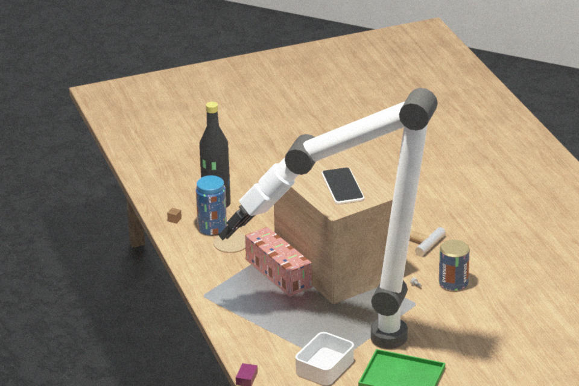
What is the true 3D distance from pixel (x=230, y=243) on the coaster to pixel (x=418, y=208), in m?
Around 0.52 metres.
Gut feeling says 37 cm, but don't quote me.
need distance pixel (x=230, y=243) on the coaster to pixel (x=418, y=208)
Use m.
0.52 metres
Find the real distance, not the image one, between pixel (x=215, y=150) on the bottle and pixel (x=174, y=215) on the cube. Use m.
roughly 0.2 metres
